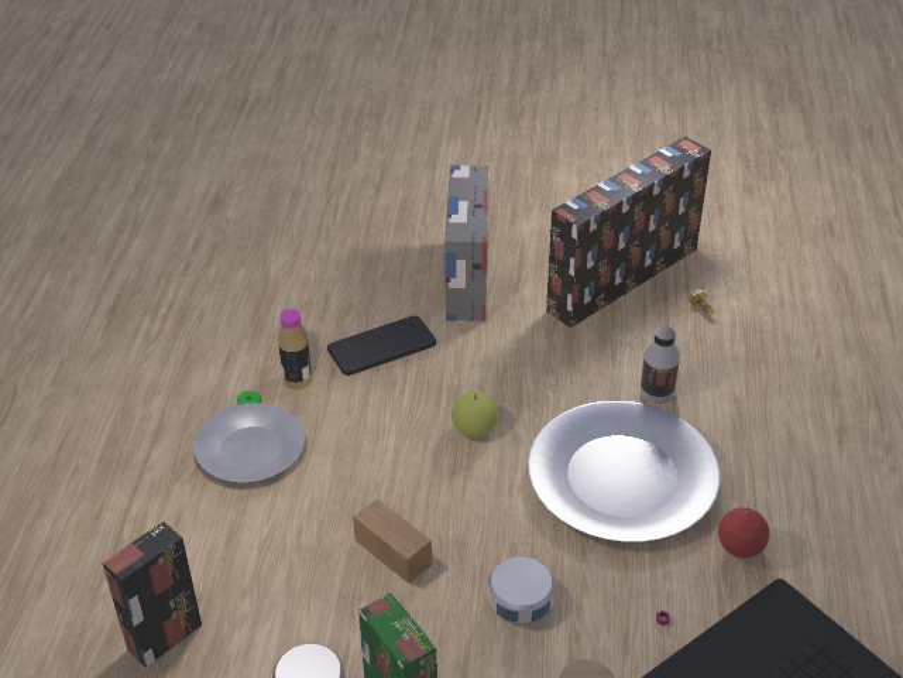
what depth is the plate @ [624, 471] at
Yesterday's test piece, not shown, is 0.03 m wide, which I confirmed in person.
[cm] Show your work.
Actual size ≈ 26.3 cm
Endpoints: (529, 471), (718, 471)
Size in pixels = 718 − 529 = 189 px
Focal length ≈ 1300 px
Distance = focal length × actual size / size in pixels = 1300 × 26.3 / 189 = 180.9 cm
